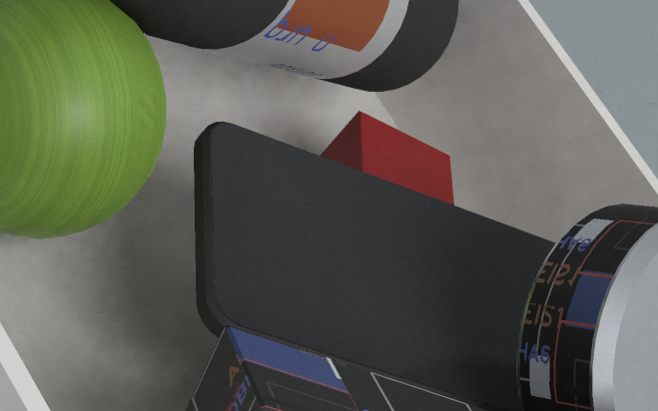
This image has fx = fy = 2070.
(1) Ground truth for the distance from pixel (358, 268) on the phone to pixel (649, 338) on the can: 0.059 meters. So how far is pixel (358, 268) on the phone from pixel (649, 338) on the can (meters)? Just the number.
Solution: 0.059
